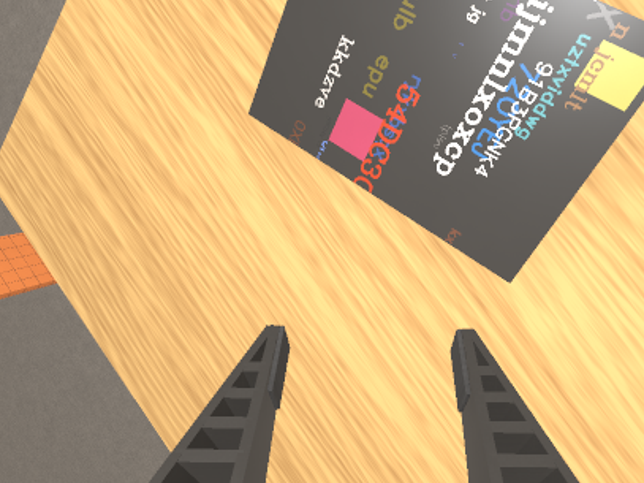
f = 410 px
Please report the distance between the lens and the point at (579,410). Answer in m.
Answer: 0.259 m
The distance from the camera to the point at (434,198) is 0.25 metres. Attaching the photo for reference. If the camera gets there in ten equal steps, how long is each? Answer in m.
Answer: 0.025 m
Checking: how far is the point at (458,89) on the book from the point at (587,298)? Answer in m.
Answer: 0.156 m
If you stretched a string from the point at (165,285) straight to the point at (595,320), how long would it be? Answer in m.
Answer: 0.393 m
